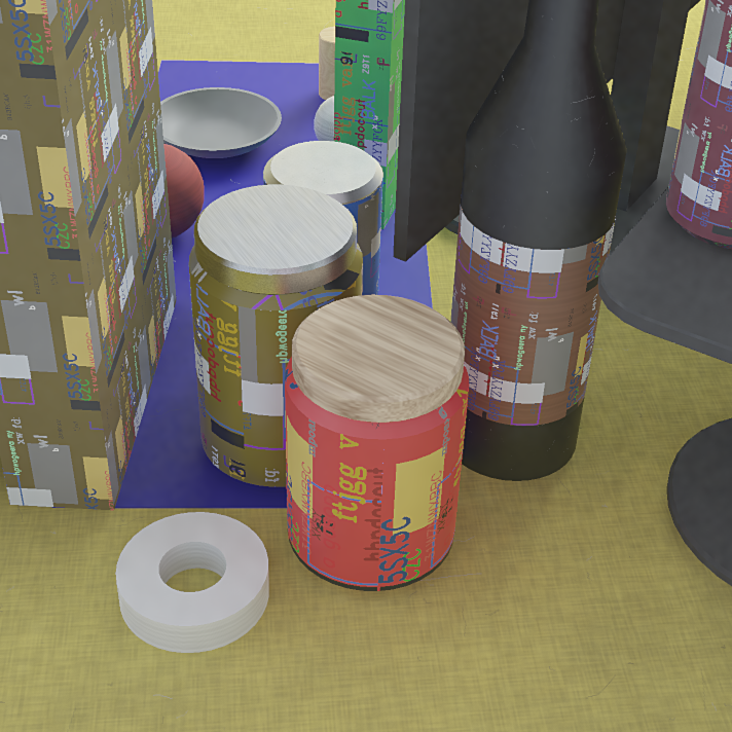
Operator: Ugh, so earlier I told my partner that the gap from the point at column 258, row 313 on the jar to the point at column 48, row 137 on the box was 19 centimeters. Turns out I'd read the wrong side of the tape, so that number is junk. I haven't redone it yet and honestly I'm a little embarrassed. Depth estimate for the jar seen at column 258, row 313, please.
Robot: approximately 60.2 centimeters
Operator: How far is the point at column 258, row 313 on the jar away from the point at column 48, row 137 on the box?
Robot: approximately 12.9 centimeters
